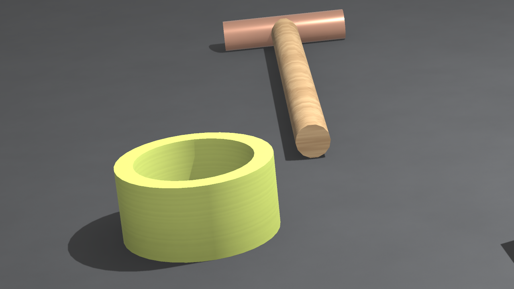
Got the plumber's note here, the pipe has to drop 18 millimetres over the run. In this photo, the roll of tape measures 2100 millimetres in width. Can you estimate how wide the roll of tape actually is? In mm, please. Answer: It looks closer to 98 millimetres, so I'd double-check that 2100 millimetres.
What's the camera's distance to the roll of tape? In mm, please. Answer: 840 millimetres
